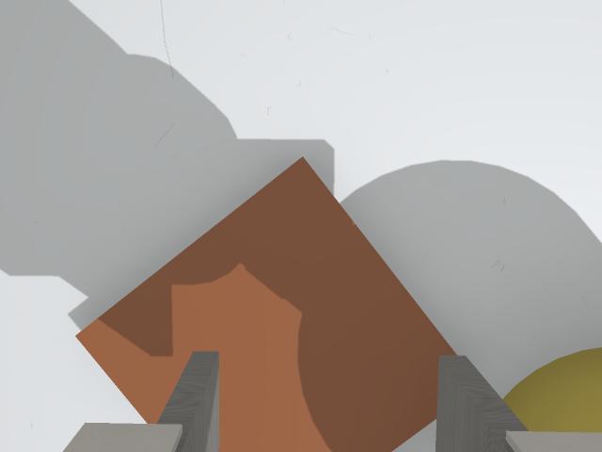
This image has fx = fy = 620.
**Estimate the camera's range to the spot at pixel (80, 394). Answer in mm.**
182

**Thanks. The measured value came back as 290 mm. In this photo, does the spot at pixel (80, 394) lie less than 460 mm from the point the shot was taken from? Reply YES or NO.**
YES

